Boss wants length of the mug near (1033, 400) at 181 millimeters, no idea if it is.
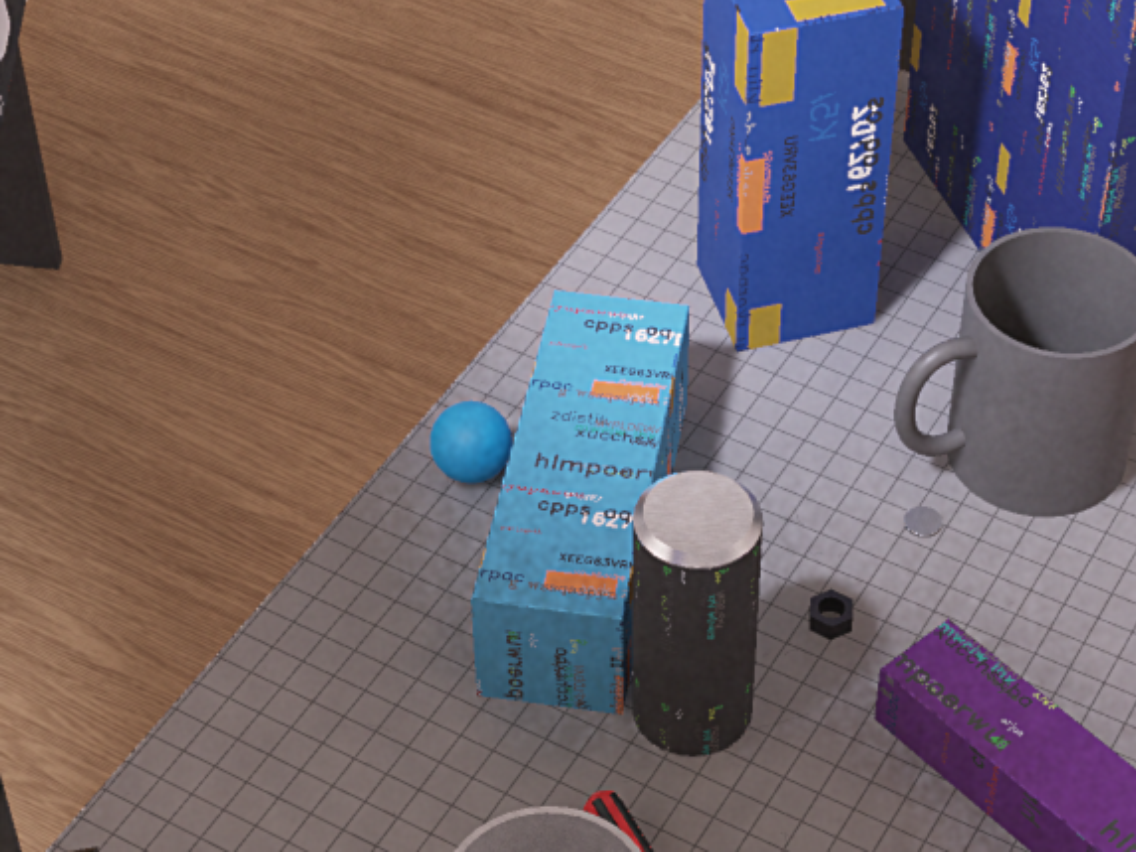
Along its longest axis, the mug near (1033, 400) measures 136 millimeters.
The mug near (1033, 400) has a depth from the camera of 1190 millimeters.
